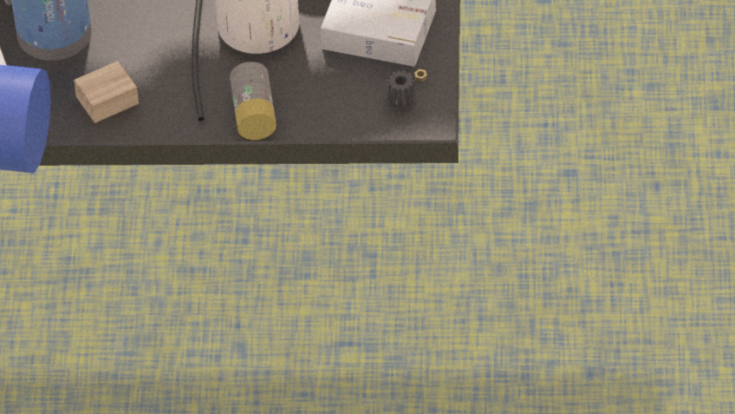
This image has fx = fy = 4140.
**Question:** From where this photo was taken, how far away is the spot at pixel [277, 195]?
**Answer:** About 442 centimetres

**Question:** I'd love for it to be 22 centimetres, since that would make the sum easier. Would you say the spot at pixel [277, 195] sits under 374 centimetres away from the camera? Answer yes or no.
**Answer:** No

